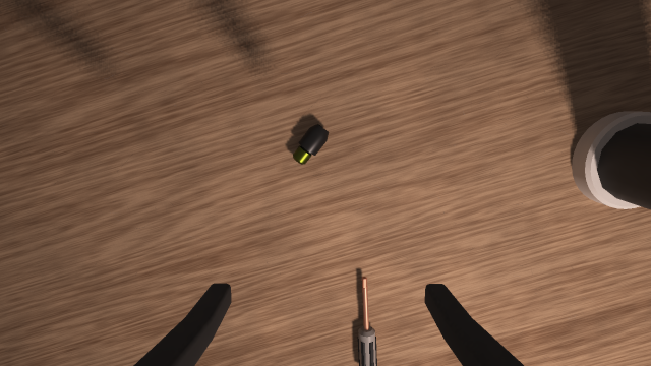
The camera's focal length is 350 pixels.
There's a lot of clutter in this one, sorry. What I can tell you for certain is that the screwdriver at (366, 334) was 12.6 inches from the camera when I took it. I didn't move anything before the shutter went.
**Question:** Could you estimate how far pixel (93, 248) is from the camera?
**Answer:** 12.3 inches

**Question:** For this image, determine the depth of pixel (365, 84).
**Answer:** 11.3 inches

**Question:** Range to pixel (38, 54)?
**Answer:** 10.9 inches

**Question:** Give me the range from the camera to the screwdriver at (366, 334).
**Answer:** 12.6 inches

